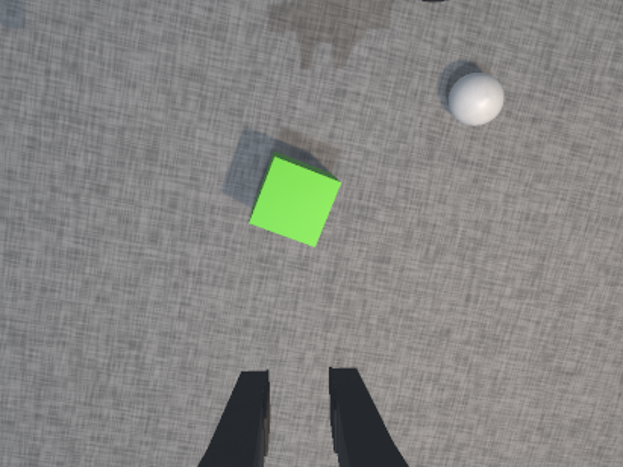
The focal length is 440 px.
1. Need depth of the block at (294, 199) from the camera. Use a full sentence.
The z-distance from the camera to the block at (294, 199) is 37cm.
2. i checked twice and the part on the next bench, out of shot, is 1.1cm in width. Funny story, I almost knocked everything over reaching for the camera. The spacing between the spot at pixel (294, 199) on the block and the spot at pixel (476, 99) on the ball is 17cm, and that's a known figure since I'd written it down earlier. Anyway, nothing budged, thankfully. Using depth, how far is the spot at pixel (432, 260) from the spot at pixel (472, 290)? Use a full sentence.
The vector from the spot at pixel (432, 260) to the spot at pixel (472, 290) has a length of 5cm.
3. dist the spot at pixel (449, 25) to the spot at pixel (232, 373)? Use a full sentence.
A string stretched from the spot at pixel (449, 25) to the spot at pixel (232, 373) would measure 38cm.
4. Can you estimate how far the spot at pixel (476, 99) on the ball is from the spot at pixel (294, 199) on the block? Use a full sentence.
A string stretched from the spot at pixel (294, 199) on the block to the spot at pixel (476, 99) on the ball would measure 17cm.
